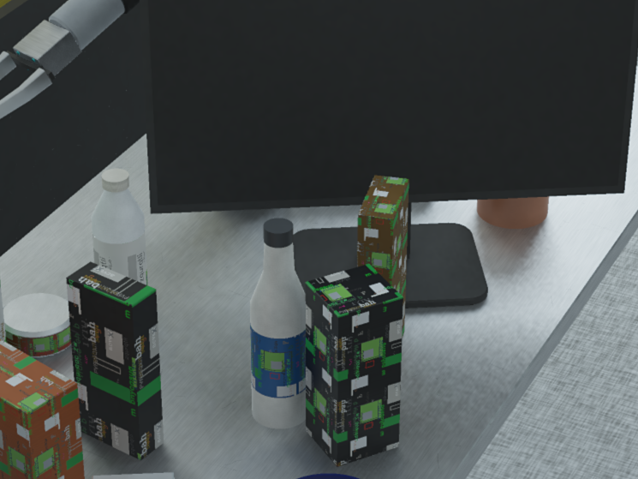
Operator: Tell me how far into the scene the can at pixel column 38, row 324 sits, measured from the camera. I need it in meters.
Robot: 2.16 m
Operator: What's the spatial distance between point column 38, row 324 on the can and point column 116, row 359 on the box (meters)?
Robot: 0.22 m
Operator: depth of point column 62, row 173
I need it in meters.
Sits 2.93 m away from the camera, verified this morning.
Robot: 2.93 m
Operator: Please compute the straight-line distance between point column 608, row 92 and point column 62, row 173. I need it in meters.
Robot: 0.97 m
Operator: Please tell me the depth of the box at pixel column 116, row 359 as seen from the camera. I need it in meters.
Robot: 2.02 m
